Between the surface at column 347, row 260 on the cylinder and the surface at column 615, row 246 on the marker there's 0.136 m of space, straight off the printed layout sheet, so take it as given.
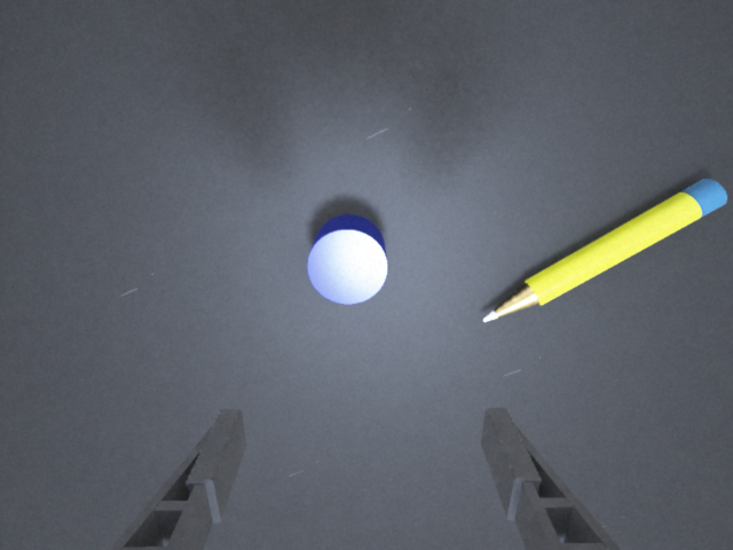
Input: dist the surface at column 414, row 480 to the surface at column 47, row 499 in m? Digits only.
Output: 0.267
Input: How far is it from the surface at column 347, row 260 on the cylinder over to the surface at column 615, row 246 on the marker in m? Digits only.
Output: 0.136
